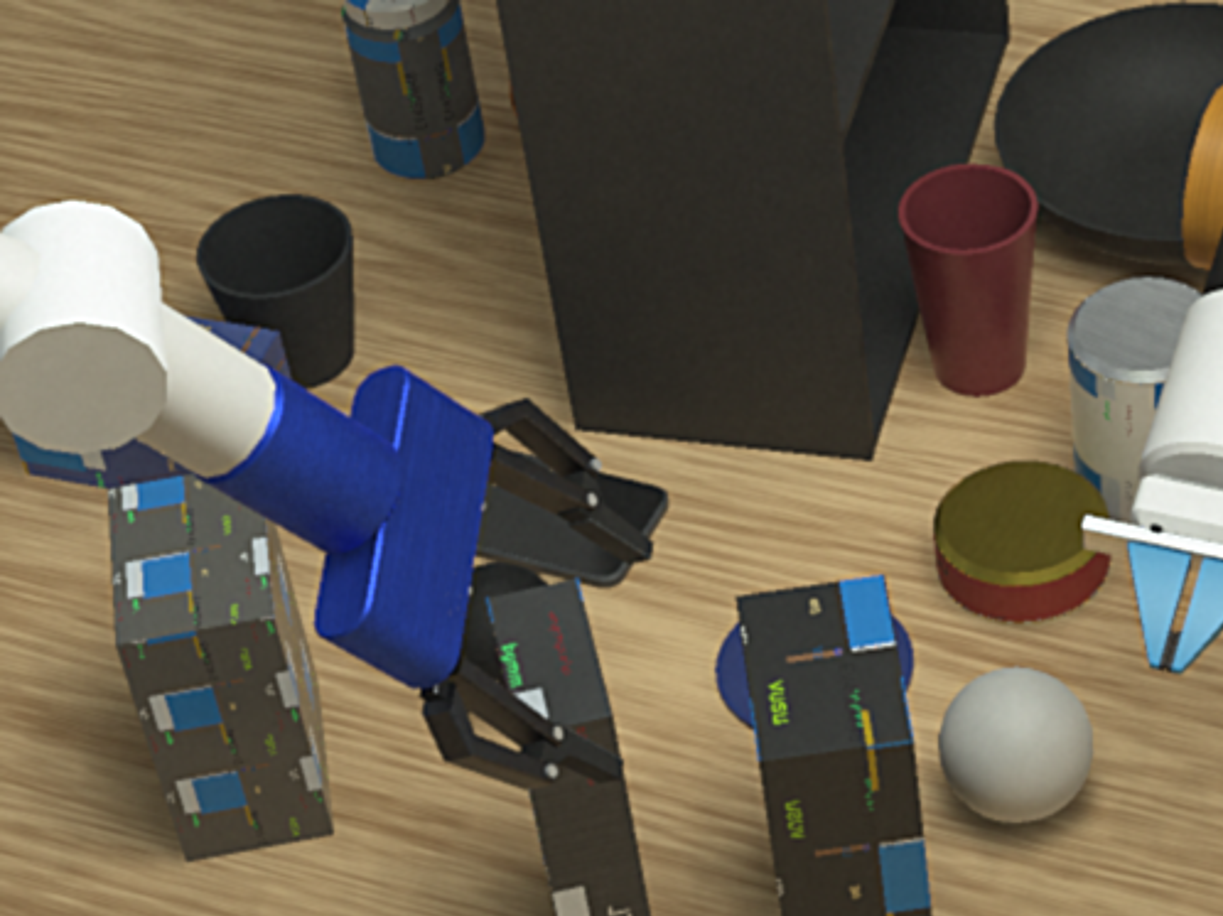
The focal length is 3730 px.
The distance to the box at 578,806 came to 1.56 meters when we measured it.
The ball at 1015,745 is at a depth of 1.66 meters.
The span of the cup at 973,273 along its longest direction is 0.12 meters.
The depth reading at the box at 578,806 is 1.56 meters.
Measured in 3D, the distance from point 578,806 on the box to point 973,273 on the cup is 0.41 meters.
